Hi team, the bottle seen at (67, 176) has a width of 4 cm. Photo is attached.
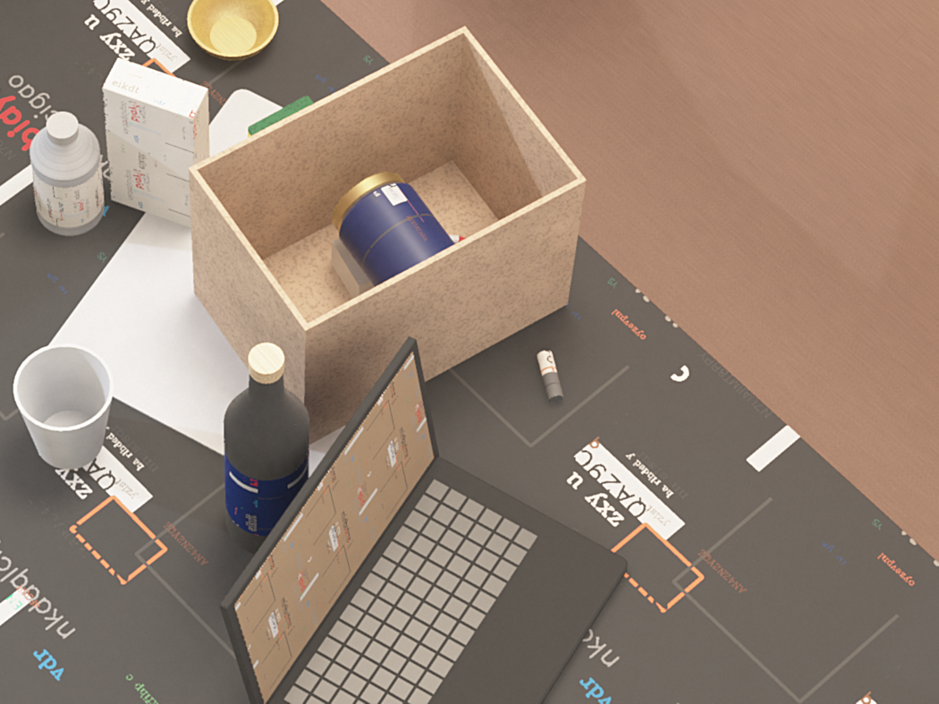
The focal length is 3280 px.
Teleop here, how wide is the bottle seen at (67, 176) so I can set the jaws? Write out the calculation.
True size ≈ 4.0 cm (as stated)
Answer: 4.0 cm
